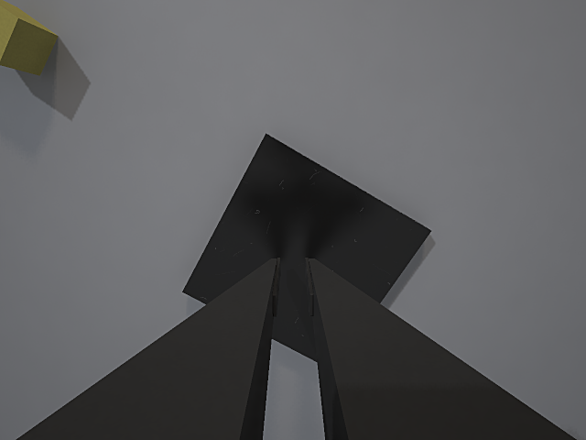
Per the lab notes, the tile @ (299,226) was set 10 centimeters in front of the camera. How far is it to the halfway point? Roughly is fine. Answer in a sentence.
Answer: That comes to 5 centimeters.
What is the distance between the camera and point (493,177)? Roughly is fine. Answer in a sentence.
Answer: The depth of point (493,177) is 10 centimeters.
